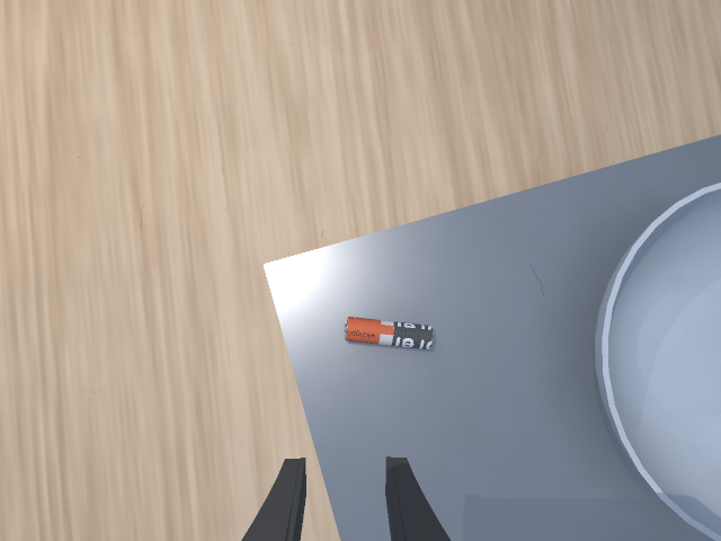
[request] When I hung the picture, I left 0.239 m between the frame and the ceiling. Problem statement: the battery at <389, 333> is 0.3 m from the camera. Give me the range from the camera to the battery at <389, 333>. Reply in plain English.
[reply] The range from the camera to the battery at <389, 333> is 0.3 m.
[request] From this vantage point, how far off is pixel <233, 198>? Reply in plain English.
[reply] Pixel <233, 198> has a depth from the camera of 0.322 m.
